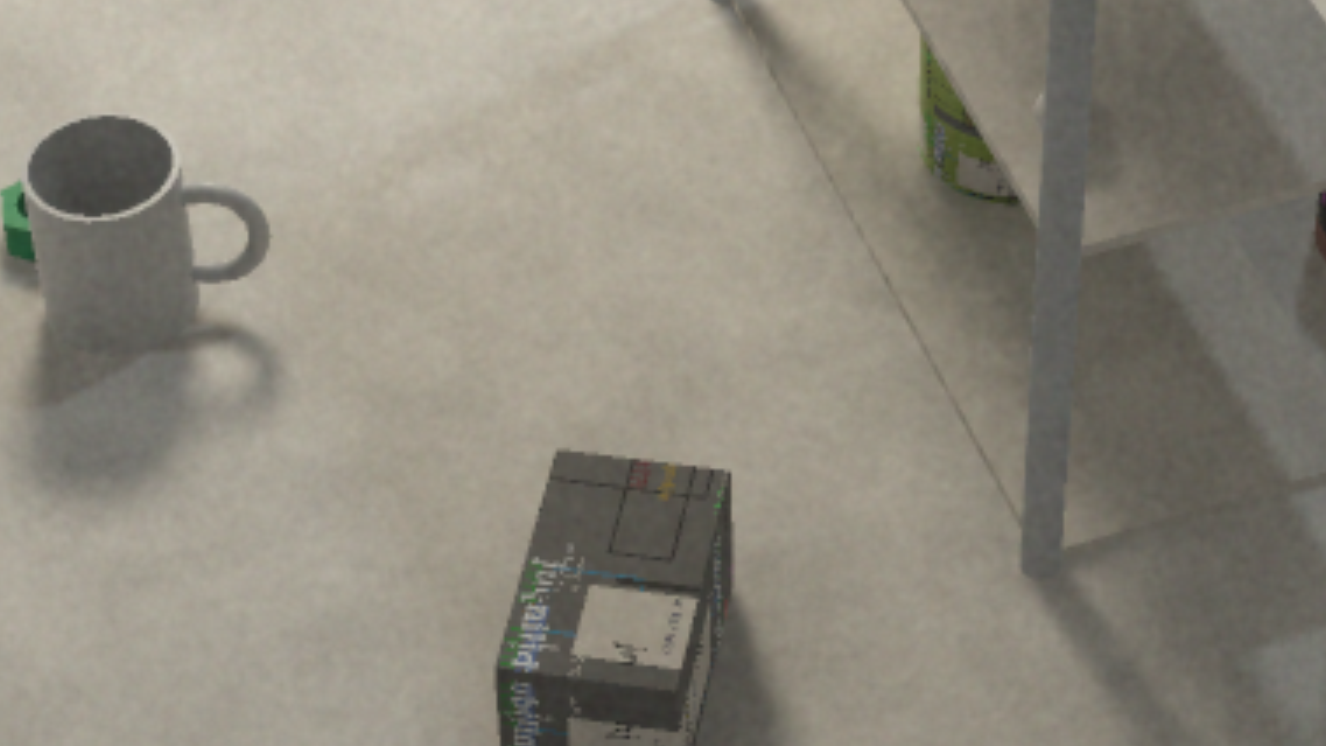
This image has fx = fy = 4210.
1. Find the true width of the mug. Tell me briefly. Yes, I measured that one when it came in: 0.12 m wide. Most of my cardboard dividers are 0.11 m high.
0.12 m wide.
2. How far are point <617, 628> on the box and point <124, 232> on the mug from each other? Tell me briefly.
0.37 m
